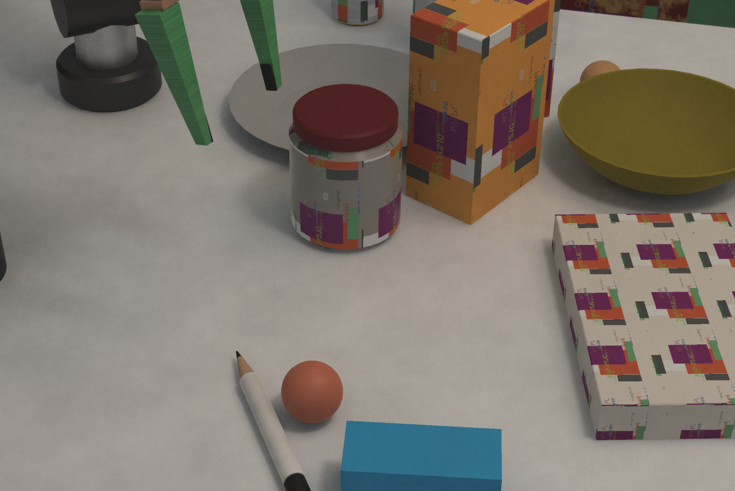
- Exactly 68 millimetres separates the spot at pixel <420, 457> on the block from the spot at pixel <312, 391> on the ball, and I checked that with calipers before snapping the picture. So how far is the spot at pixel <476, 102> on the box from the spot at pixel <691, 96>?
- 196 millimetres
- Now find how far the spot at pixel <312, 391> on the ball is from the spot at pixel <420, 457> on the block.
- 68 millimetres
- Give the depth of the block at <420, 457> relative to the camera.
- 588 millimetres
